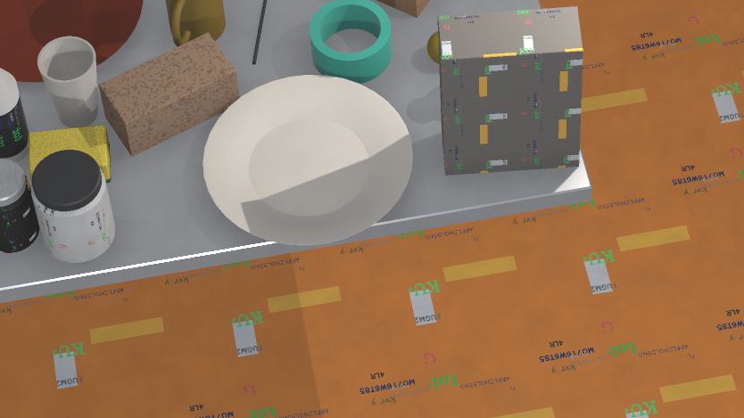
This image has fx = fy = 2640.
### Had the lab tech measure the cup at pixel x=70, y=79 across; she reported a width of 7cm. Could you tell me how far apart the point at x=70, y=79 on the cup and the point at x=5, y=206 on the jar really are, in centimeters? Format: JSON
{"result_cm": 21}

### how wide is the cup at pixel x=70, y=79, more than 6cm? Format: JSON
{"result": true}

